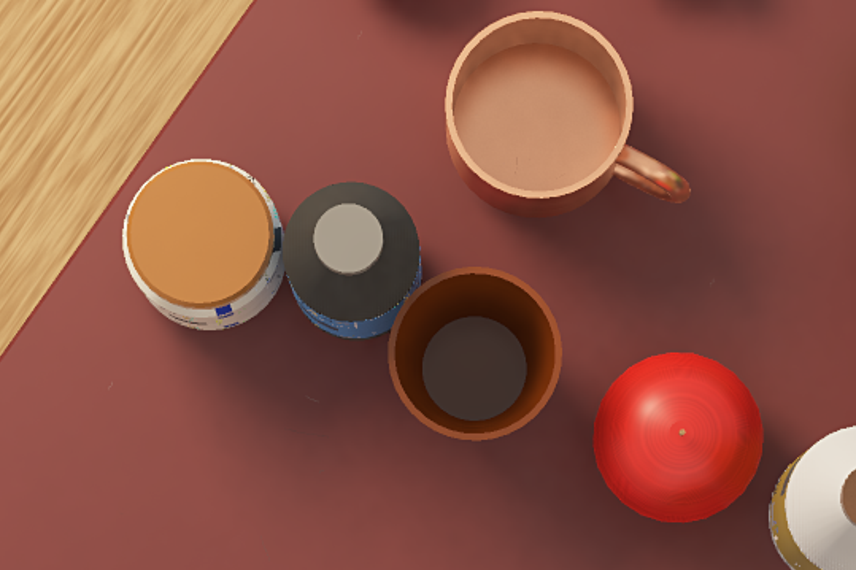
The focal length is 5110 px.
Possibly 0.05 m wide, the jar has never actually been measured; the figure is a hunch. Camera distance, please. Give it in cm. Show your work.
Real span ≈ 7.1 cm
Edge pixels: (134, 280), (275, 209)
Span in the image = sqrt((275 - 134)^2 + (280 - 209)^2) = 158 px
Distance = focal length * real span / span in the image = 5110 * 7.1 / 158 = 229.6 cm
